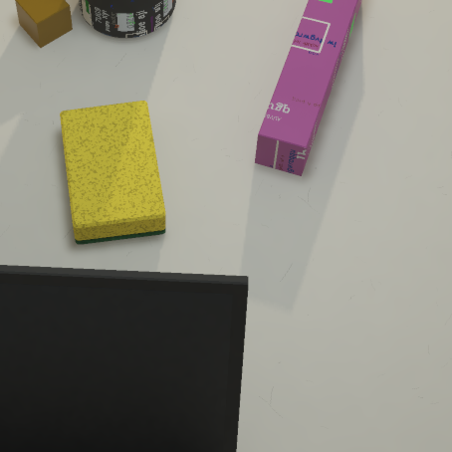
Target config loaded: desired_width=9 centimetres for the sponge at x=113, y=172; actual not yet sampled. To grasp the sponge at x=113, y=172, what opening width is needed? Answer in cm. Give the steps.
Depth ≈ 91.4 cm
Edges: (66, 178), (157, 166)
Apparent size = √((157 − 66)² + (178 − 166)²) = 92 px
Focal length ≈ 1140 px
Physical size = depth × apparent size ÷ focal length = 91.4 × 92 ÷ 1140 = 7.4 cm
